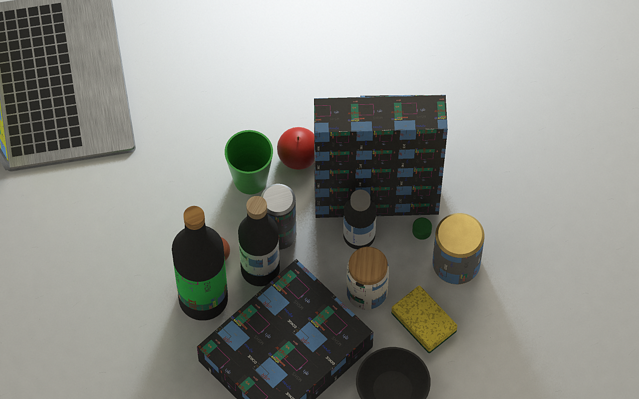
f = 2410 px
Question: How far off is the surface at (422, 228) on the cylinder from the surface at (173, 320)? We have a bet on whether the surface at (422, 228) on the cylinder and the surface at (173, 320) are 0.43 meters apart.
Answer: 0.41 meters

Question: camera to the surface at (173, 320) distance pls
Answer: 3.68 meters

